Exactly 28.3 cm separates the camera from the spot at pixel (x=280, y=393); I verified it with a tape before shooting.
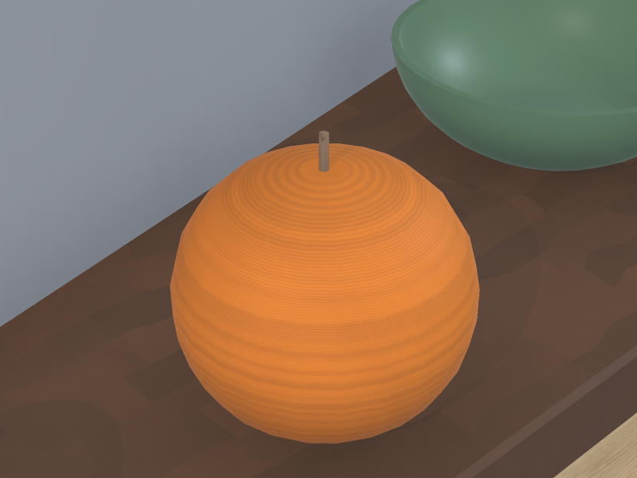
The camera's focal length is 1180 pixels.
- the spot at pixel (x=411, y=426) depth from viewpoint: 32.5 cm
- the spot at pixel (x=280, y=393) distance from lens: 28.3 cm
